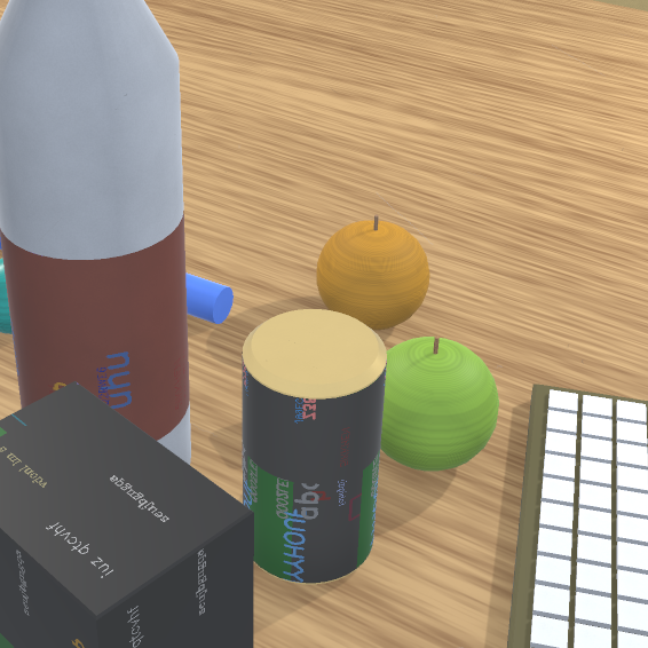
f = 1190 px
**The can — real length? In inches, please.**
5.2 inches

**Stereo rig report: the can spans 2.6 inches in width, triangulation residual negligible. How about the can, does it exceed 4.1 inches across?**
no

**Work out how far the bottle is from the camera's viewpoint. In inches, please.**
21.2 inches

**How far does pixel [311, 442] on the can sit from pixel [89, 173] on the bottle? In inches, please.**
6.3 inches

